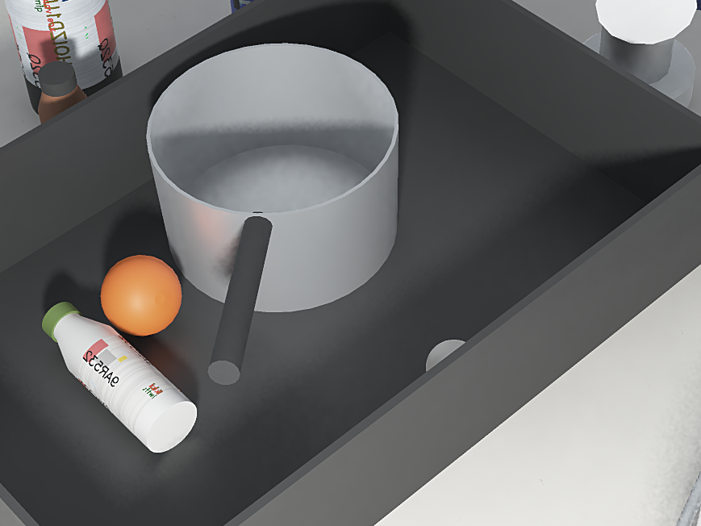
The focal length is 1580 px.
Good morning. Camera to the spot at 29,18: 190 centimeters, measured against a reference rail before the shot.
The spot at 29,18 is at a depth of 190 centimeters.
